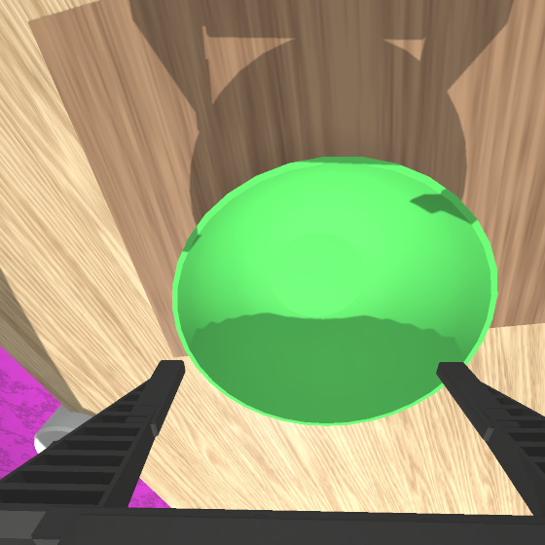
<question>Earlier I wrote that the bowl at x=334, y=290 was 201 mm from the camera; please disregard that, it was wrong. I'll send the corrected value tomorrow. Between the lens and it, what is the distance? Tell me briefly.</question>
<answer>Maybe 212 mm.</answer>
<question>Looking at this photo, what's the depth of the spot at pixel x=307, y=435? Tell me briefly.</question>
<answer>Roughly 300 mm from the viewpoint.</answer>
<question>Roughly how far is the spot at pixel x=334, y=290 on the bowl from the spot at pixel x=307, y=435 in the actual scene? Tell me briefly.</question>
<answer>Straight line: 190 mm.</answer>
